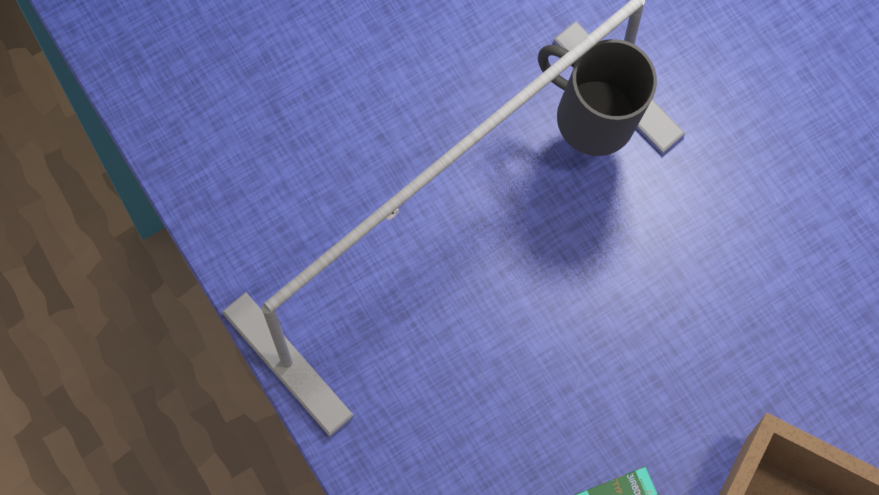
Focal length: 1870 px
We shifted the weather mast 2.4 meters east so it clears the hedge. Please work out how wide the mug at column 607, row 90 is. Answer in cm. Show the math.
Depth ~ 168.4 cm
Opposite edges: (575, 60), (634, 131)
Apparent span = sqrt((634 - 575)**2 + (131 - 60)**2) = 92 px
Real span = depth * apparent span / focal length = 168.4 * 92 / 1870 = 8.3 cm
